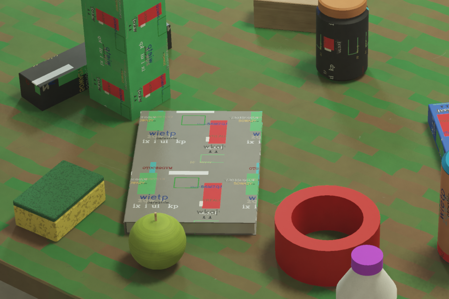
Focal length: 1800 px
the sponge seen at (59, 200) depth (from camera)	1.95m.
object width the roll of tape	0.11m.
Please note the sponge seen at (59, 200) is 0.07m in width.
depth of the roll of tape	2.05m.
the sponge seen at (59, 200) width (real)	0.07m.
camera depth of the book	2.13m.
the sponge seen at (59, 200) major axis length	0.1m.
